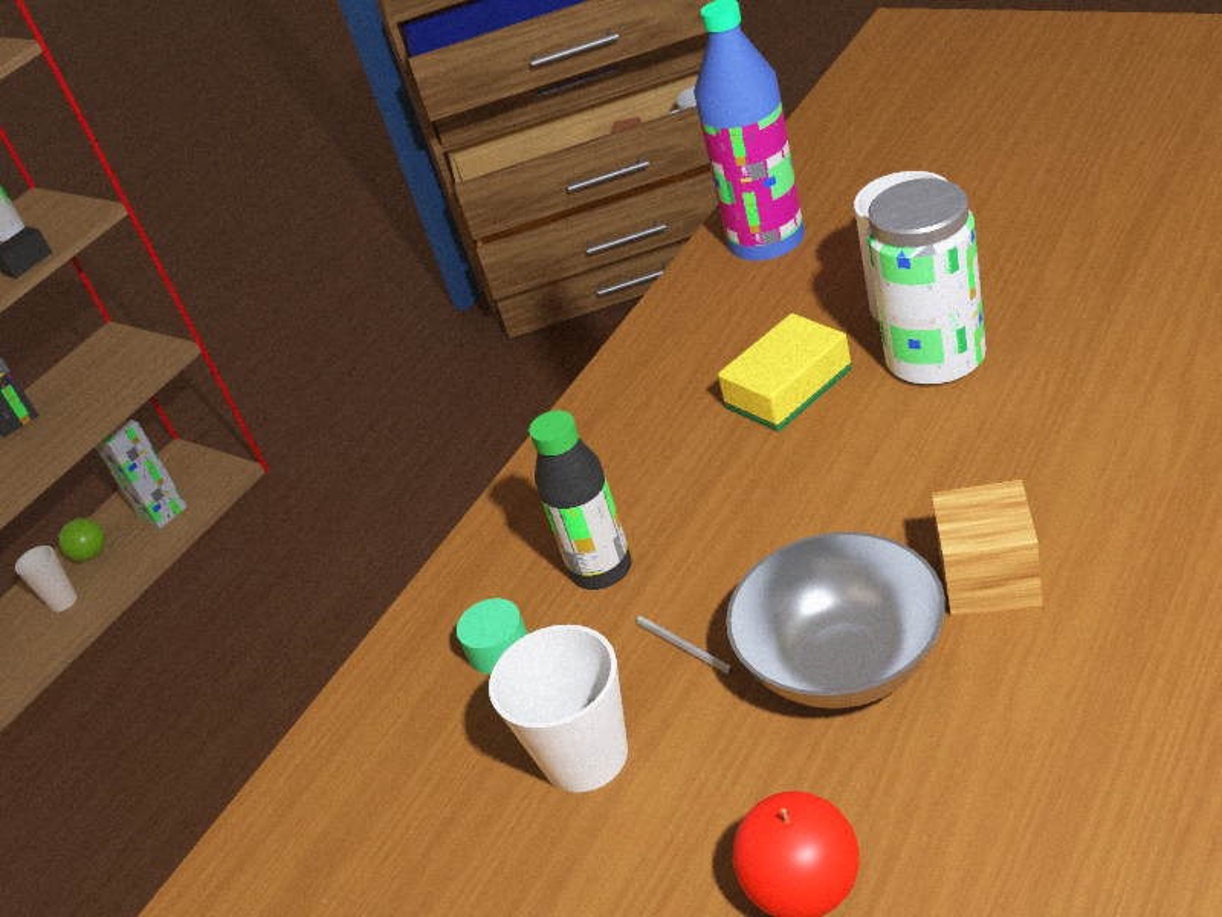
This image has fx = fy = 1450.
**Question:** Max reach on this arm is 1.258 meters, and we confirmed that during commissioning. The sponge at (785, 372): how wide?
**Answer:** 0.064 meters

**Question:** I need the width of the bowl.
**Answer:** 0.132 meters

